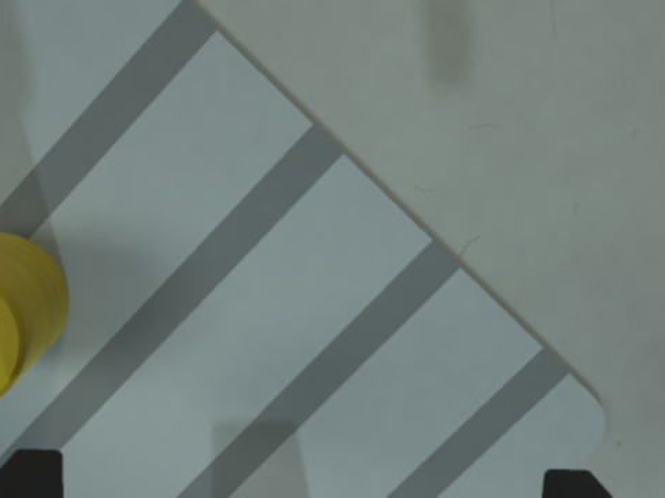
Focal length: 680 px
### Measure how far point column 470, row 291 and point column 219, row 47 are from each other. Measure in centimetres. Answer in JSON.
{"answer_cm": 8.8}

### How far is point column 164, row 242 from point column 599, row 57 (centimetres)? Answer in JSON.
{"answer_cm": 11.8}

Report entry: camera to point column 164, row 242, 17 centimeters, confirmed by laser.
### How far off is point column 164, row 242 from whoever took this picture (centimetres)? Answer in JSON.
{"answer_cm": 17}

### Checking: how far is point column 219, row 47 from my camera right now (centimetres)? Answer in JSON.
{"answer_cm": 16.2}

